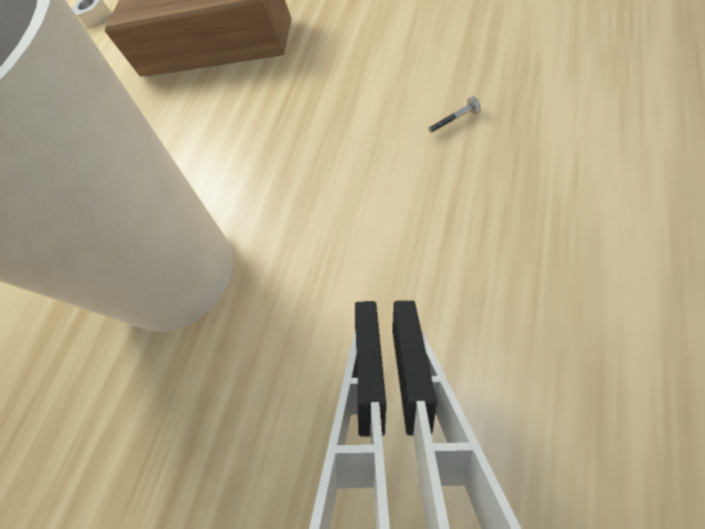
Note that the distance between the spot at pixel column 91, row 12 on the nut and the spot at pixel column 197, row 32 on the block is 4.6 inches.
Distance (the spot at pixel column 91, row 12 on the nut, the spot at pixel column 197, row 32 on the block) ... 4.6 inches
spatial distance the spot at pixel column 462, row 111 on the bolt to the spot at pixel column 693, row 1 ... 4.4 inches
